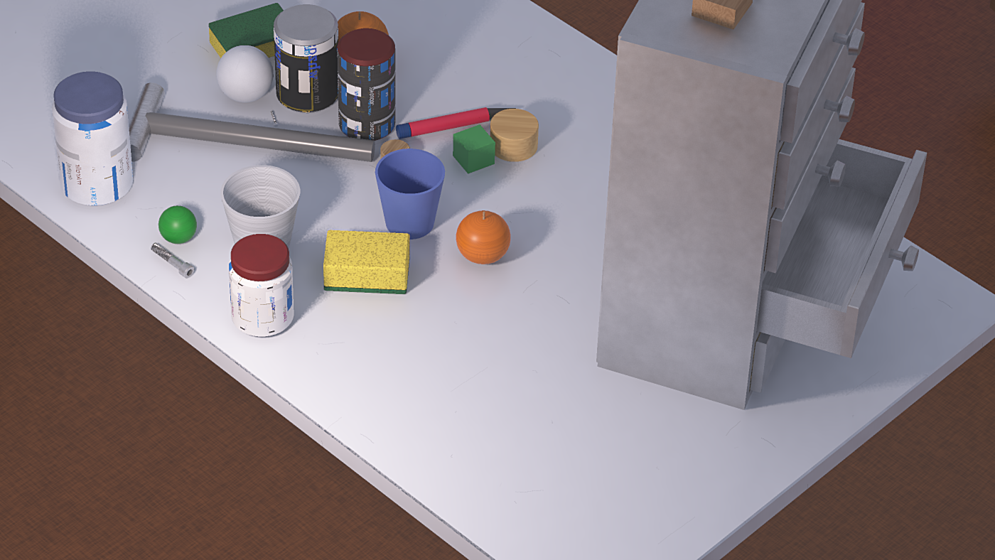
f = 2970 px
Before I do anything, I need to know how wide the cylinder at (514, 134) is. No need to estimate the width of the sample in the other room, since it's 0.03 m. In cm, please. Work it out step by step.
Depth ≈ 340.0 cm
Edge pixels: (490, 135), (537, 135)
Size in pixels = 537 - 490 = 47 px
Real size = depth * size in pixels / focal length = 340.0 * 47 / 2970 = 5.4 cm
